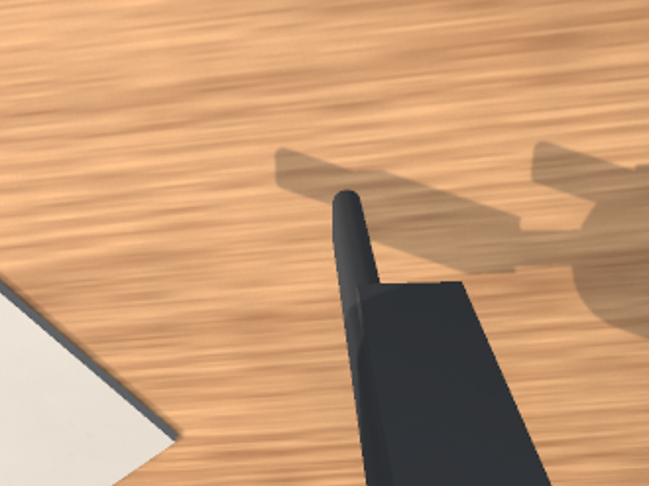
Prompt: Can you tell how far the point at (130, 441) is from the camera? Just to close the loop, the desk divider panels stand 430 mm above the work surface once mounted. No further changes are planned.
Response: Roughly 305 mm

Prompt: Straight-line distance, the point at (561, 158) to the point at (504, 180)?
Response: Roughly 20 mm

